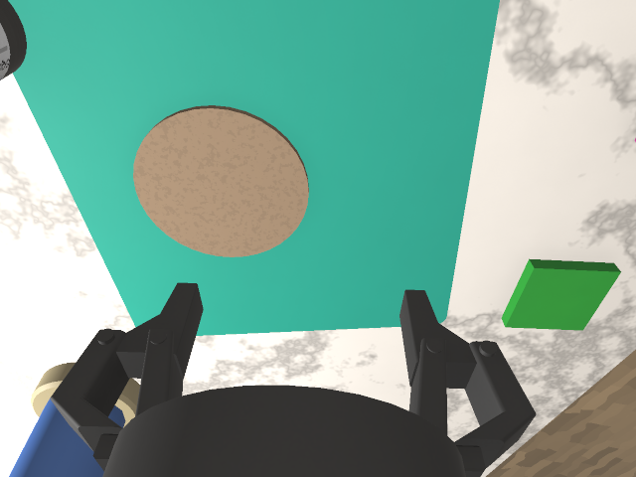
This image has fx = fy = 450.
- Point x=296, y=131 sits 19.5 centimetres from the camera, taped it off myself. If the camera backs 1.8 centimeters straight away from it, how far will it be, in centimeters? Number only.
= 21.3
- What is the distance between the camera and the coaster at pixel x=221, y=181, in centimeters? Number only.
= 20.7
